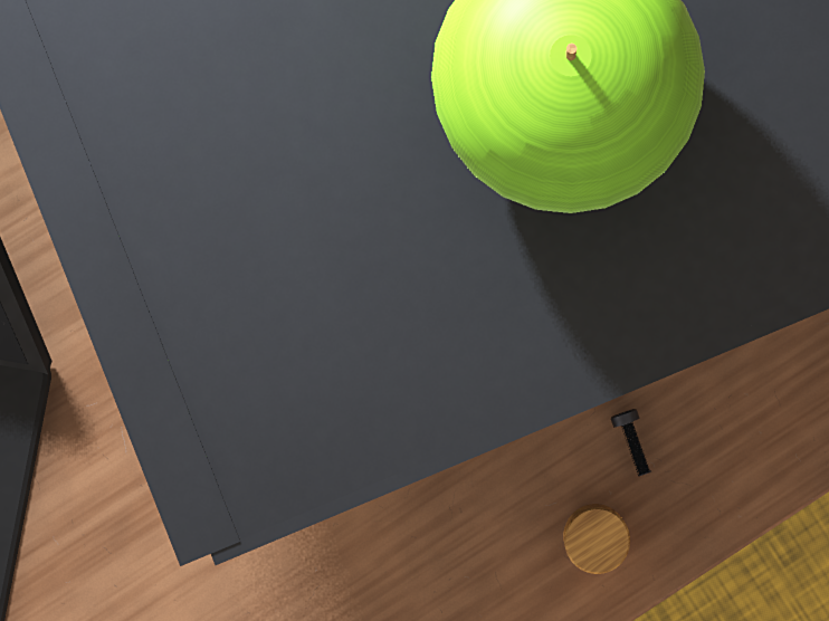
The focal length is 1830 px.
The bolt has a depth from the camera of 98.6 cm.
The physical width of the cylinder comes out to 3.4 cm.
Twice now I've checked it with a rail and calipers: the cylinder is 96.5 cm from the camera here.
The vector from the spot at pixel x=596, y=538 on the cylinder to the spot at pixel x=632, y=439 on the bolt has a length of 5.8 cm.
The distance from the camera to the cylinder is 96.5 cm.
